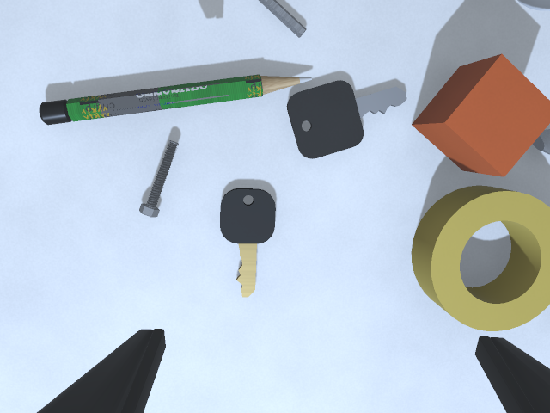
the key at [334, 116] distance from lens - 17.5 centimetres
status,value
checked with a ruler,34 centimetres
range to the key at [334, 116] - 34 centimetres
